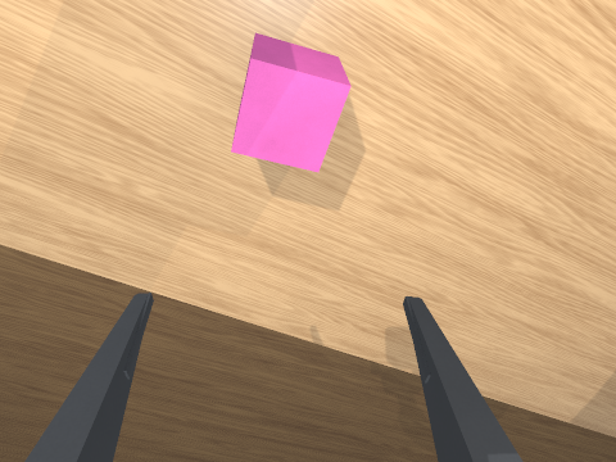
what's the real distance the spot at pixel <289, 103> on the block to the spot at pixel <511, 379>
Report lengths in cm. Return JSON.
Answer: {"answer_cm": 50.8}
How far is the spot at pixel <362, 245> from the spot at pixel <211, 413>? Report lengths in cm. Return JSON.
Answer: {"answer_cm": 221.9}
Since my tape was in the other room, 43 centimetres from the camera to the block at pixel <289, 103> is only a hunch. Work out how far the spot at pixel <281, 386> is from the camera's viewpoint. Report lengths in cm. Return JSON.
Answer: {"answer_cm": 209.8}
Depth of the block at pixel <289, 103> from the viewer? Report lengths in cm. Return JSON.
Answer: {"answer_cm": 23.2}
